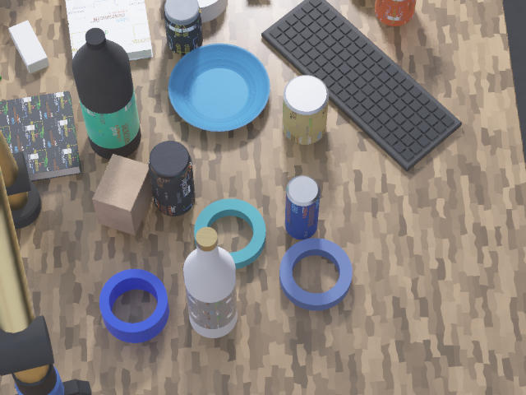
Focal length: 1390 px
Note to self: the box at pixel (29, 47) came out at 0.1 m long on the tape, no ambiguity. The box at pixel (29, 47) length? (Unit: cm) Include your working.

Physical size ~ 10.0 cm (from the question)
There's nothing to calculate: the length is 10.0 cm.
